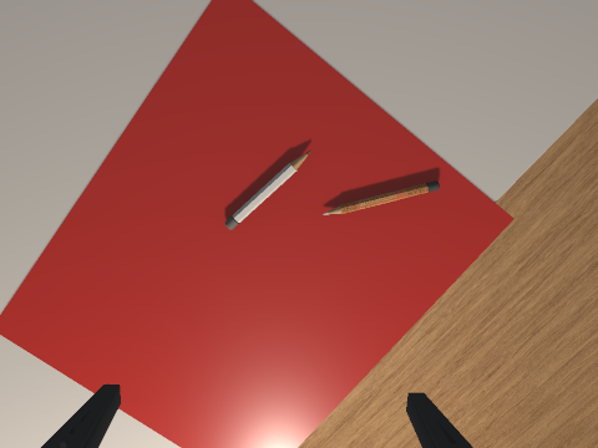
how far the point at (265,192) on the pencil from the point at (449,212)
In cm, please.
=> 17
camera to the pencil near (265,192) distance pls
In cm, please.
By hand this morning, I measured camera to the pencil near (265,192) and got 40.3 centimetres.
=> 40.3
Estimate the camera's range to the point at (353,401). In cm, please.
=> 139.5
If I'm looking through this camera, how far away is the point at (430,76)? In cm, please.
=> 39.5
